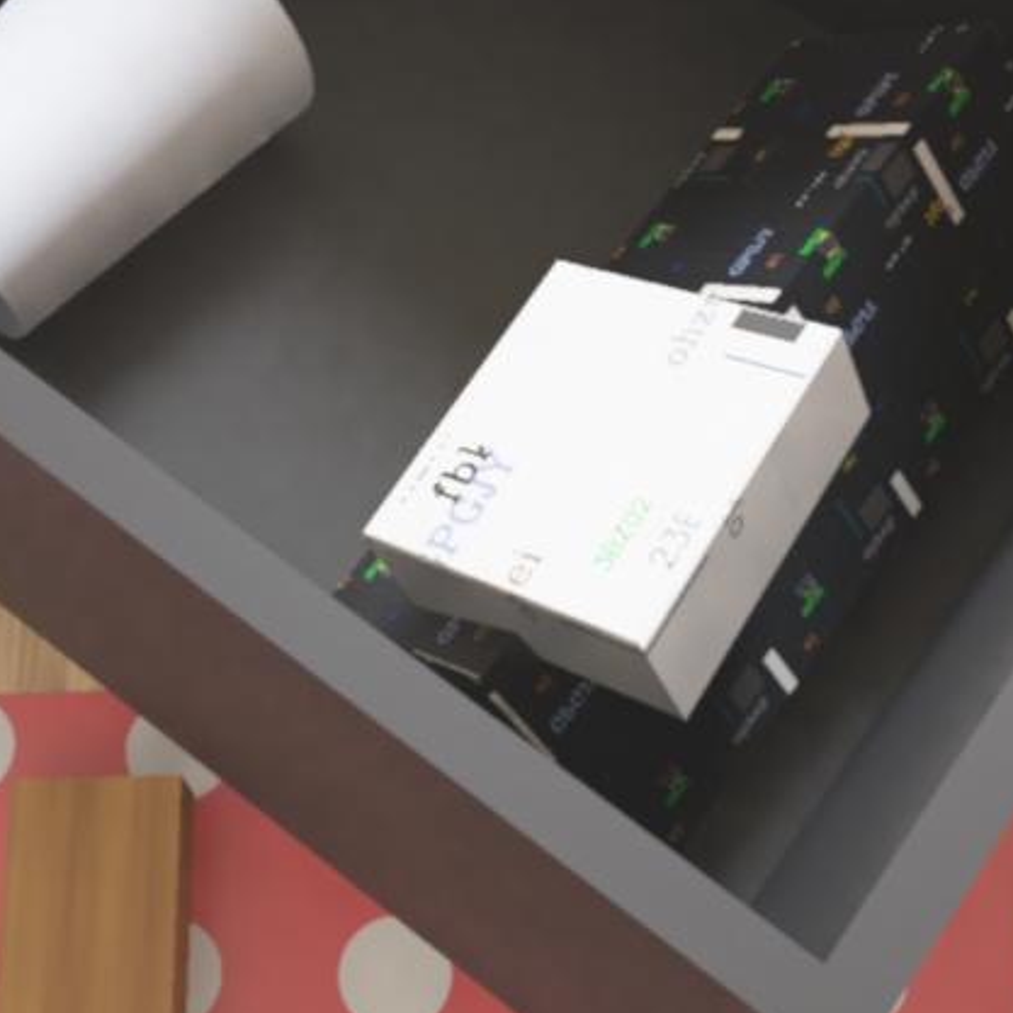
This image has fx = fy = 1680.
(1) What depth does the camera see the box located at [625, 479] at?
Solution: roughly 33 cm
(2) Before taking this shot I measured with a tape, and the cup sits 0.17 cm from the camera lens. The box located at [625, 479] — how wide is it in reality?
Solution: roughly 7.6 cm
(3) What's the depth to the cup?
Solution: It looks closer to 42.4 cm, so I'd double-check that 0.17 cm.
